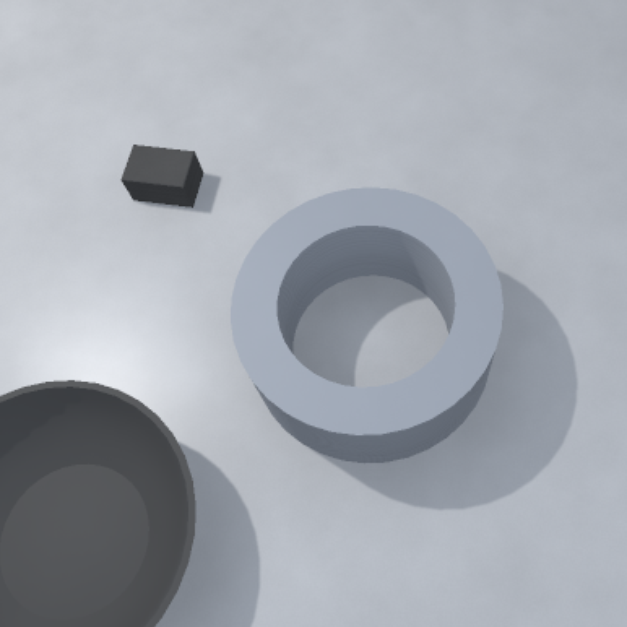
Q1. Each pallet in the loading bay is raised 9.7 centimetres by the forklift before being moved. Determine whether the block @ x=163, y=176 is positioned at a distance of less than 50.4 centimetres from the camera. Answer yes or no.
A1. Yes.

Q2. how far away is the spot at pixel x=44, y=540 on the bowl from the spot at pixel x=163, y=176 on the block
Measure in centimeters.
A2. 18.4 centimetres.

